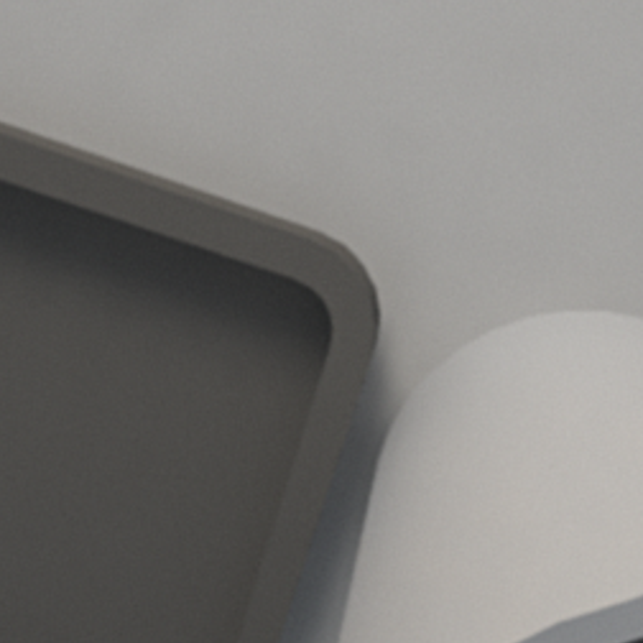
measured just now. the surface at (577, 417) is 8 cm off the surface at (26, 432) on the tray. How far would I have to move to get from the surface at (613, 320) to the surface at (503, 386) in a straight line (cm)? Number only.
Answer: 3
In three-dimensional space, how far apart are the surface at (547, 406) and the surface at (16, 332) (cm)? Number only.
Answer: 7
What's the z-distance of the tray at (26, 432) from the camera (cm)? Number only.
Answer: 13
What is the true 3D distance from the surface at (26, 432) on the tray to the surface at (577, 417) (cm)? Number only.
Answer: 8
